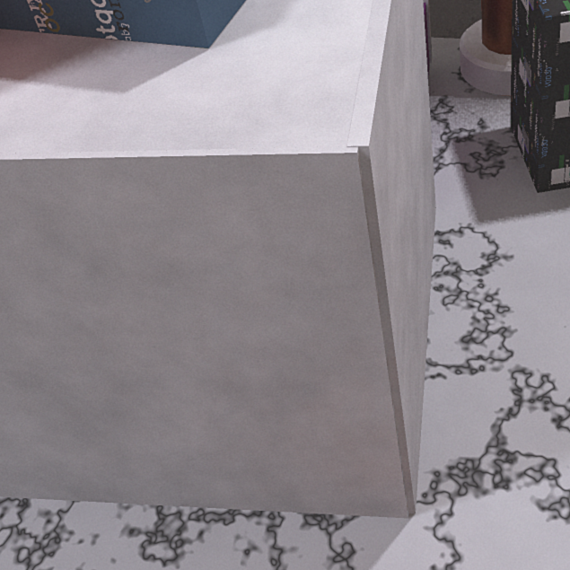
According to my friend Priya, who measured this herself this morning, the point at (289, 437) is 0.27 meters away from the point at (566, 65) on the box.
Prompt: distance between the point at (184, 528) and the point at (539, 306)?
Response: 0.23 meters

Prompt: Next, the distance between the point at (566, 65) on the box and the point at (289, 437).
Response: 0.27 meters

